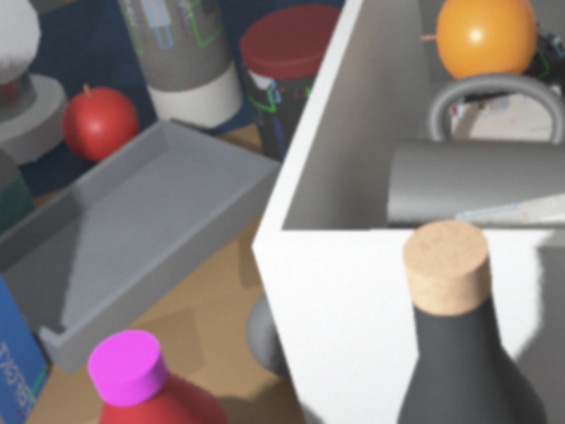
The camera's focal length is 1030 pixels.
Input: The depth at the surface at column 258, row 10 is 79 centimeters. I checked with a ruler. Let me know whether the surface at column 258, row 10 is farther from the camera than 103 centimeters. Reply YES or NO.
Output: NO
